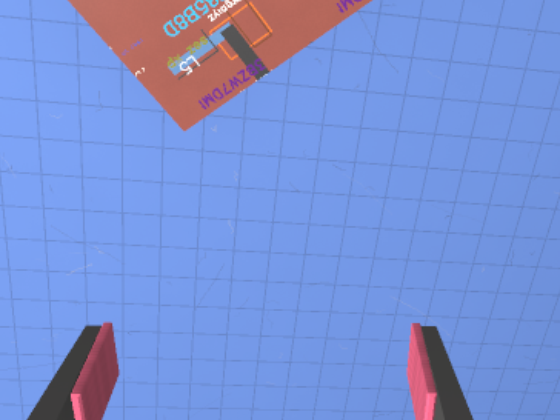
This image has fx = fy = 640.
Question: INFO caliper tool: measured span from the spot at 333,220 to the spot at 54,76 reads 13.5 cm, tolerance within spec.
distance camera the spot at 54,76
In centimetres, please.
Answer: 25.9 cm

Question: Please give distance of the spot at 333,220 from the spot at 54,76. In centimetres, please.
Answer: 13.5 cm

